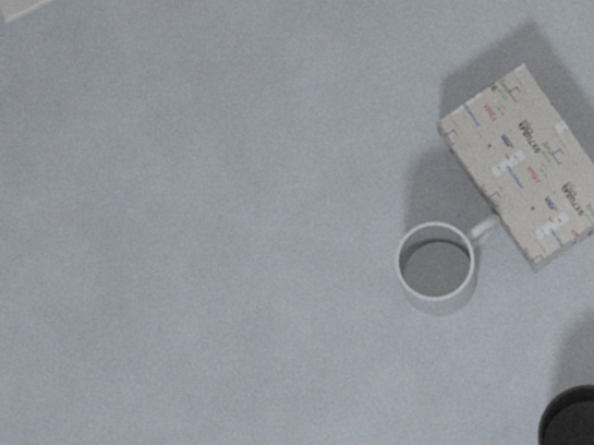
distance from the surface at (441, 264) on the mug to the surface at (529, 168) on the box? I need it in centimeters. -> About 12 centimetres
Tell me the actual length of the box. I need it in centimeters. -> About 16 centimetres
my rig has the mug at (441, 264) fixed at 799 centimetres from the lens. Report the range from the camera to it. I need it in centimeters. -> 799 centimetres
